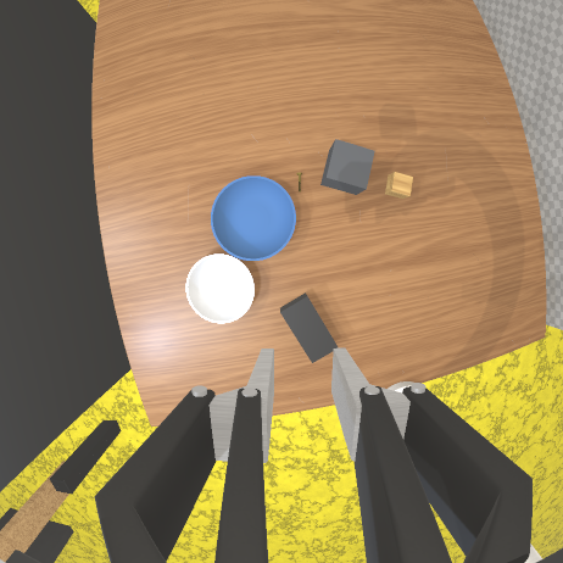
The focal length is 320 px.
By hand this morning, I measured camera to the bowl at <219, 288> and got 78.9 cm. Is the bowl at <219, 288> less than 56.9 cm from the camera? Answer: Nope
